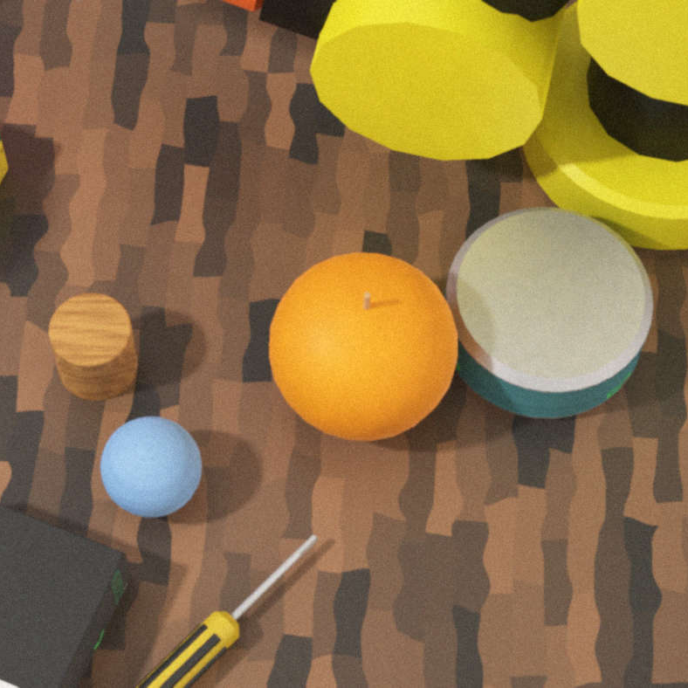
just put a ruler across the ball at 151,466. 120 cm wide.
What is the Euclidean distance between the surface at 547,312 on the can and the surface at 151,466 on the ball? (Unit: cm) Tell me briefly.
About 17.2 cm, straight-line.
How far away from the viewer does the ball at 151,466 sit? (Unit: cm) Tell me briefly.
Looks like 74 cm.
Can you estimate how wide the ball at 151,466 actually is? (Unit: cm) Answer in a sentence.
I think there's been a mix-up: it looks like 3.9 cm, not 120 cm.
